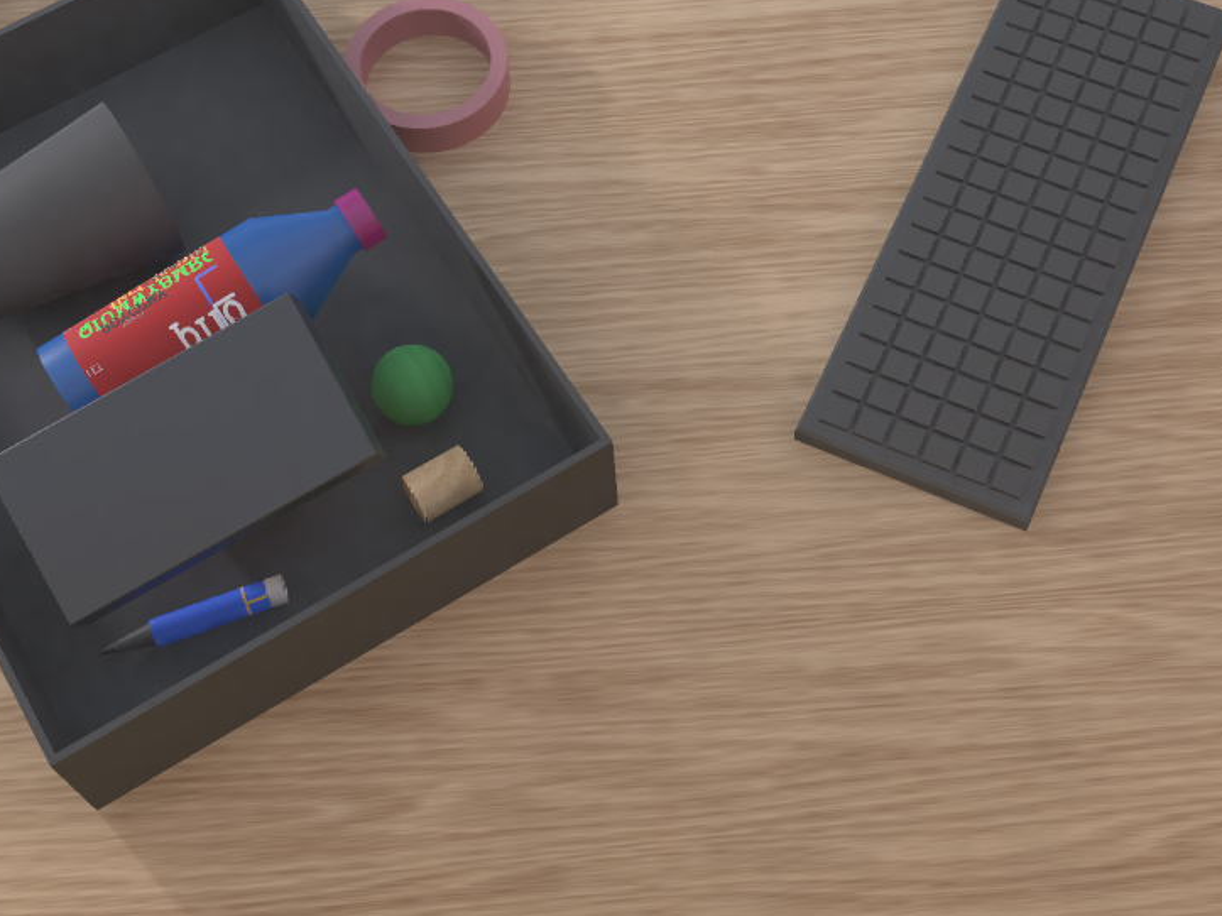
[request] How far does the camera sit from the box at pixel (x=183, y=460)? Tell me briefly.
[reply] Relative to the camera, the box at pixel (x=183, y=460) sits at a depth of 891 mm.
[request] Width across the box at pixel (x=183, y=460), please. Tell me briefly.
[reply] The span of the box at pixel (x=183, y=460) from edge to edge is 90 mm.
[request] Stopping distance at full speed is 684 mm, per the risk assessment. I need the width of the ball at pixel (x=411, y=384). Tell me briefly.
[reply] For the ball at pixel (x=411, y=384), the width is 41 mm.
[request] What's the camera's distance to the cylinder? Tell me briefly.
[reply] The distance from the camera to the cylinder is 966 mm.
